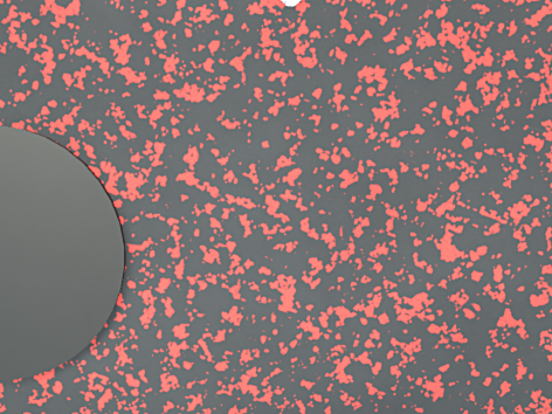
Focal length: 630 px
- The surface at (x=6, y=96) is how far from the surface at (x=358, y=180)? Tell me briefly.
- The distance is about 13.7 cm.
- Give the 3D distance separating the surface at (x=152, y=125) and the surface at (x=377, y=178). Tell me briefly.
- They're about 8.8 cm apart.
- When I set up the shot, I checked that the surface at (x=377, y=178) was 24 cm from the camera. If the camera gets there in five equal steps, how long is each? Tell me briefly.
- It works out to 4.8 cm.
